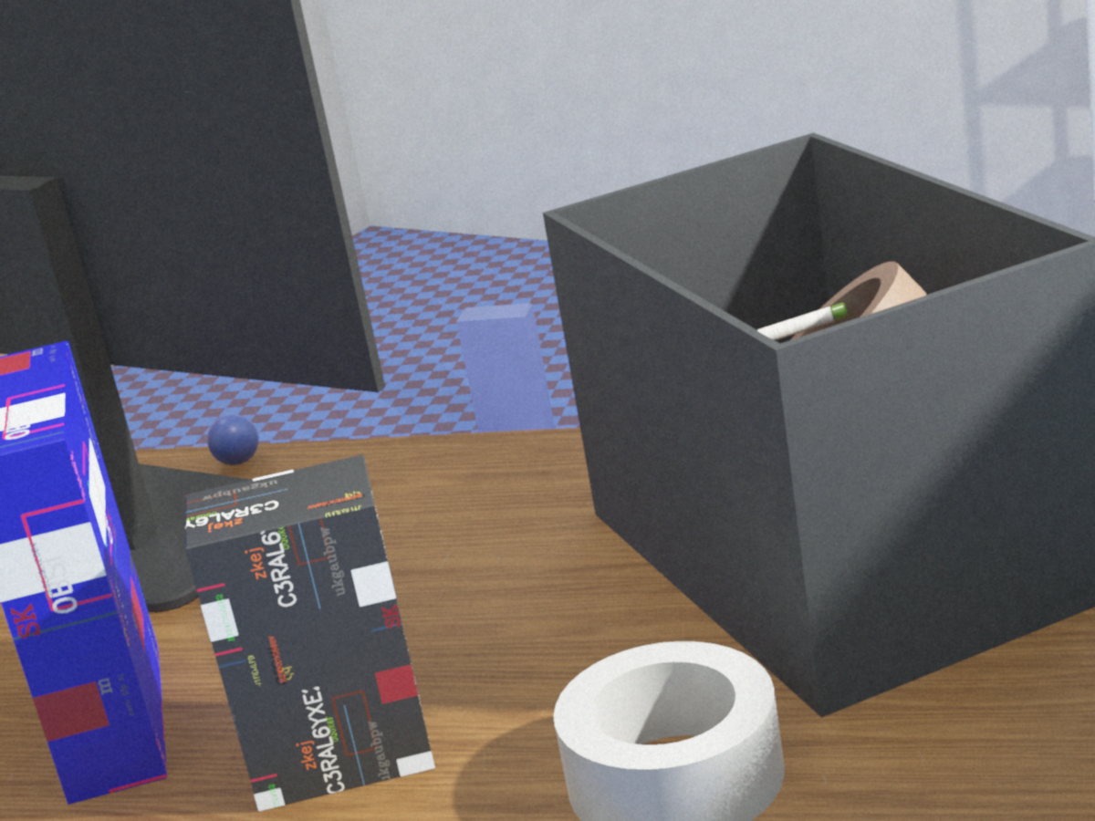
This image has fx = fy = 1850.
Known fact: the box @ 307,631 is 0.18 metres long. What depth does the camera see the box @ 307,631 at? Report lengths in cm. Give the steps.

Actual size ≈ 18.0 cm (as stated)
Edge pixels: (268, 475), (341, 791)
Size in pixels = √((341 - 268)² + (791 - 475)²) = 324 px
Distance from the camera = focal length · actual size / size in pixels = 1850 · 18.0 / 324 = 102.8 cm
